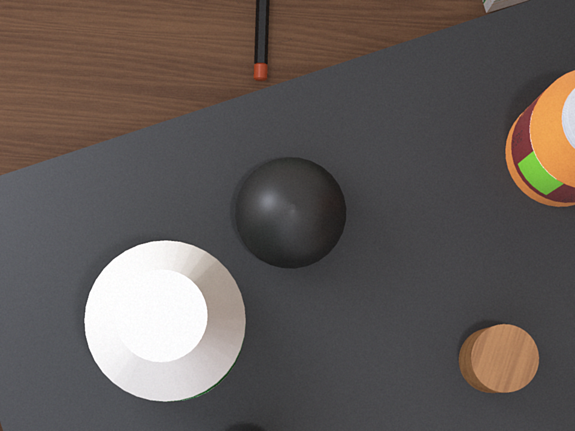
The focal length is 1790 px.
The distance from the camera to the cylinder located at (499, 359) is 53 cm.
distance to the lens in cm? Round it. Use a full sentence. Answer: Measured from the camera, the cylinder located at (499, 359) is 53 cm away.
